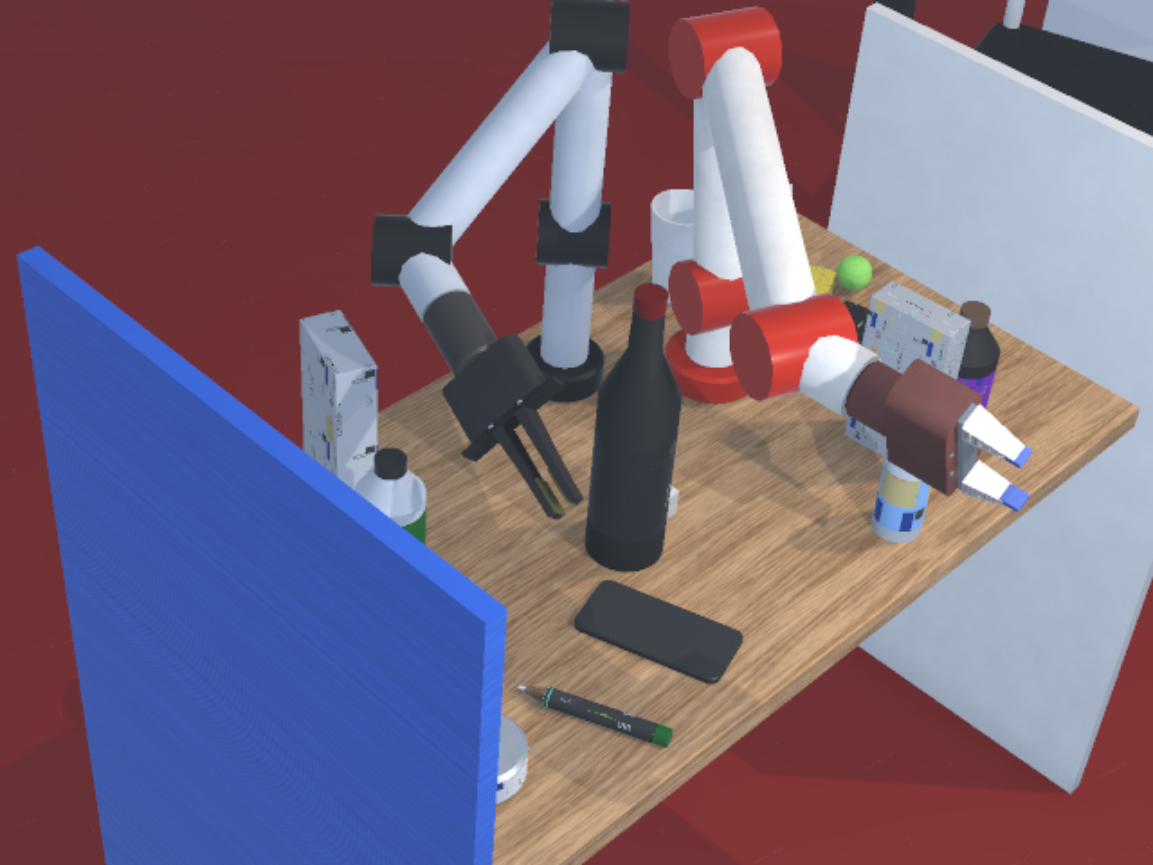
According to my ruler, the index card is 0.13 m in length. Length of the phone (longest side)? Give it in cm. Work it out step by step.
Depth: about 182.6 cm
Opposite edges: (585, 602), (731, 660)
Apparent size = sqrt((731 - 585)^2 + (660 - 602)^2) = 157 px
Focal length: about 2000 px
Physical size = depth * apparent size / focal length = 182.6 * 157 / 2000 = 14.3 cm
